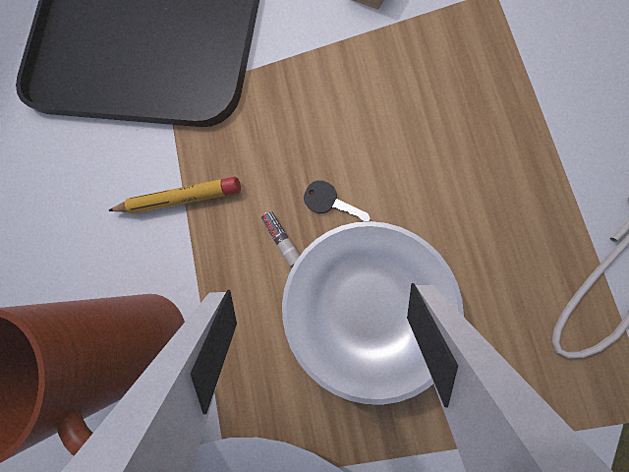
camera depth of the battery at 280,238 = 21.4 centimeters
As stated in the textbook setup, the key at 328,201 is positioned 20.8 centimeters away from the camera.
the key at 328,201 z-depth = 20.8 centimeters
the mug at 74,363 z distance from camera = 13.1 centimeters
